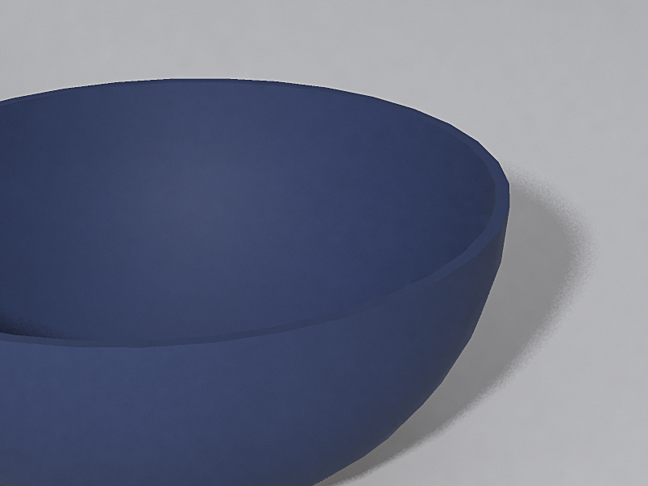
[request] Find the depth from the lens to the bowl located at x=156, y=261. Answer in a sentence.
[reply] The bowl located at x=156, y=261 sits 592 millimetres from the camera.
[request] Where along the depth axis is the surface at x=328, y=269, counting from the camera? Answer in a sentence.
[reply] The surface at x=328, y=269 has a depth from the camera of 582 millimetres.
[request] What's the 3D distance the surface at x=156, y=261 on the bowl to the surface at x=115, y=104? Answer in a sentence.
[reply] As the crow flies, the surface at x=156, y=261 on the bowl to the surface at x=115, y=104 is 39 millimetres.
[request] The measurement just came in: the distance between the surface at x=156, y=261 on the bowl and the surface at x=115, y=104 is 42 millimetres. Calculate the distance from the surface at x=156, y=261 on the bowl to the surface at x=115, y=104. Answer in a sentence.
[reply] The surface at x=156, y=261 on the bowl and the surface at x=115, y=104 are 42 millimetres apart.
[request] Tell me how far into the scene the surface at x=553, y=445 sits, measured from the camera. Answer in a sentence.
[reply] The scene depth at the surface at x=553, y=445 is 581 millimetres.
